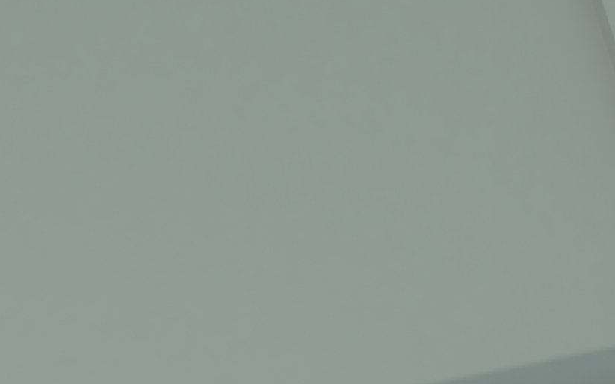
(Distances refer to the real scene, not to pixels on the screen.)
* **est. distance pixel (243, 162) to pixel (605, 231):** 3.5 inches
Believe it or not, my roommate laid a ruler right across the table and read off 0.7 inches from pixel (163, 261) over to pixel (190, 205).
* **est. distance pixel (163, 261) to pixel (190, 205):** 0.7 inches
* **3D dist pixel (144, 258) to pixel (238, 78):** 2.3 inches
